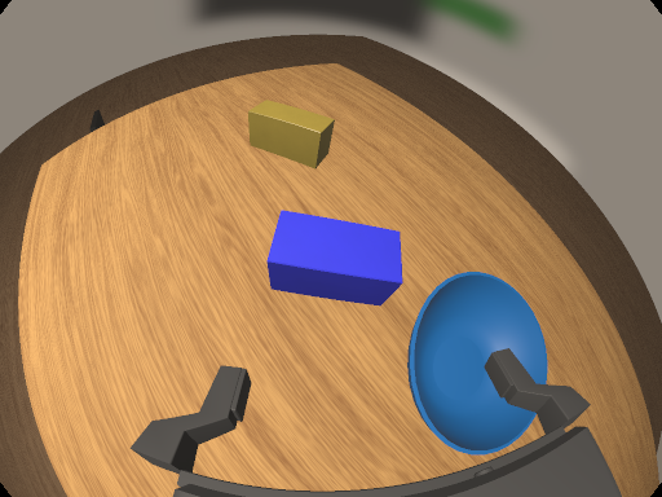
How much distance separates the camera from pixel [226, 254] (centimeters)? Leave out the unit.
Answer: 20.9
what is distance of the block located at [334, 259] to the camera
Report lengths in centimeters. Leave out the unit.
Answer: 16.7
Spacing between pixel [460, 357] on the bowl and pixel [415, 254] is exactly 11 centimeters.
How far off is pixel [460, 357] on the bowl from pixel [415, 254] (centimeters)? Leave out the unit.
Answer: 11
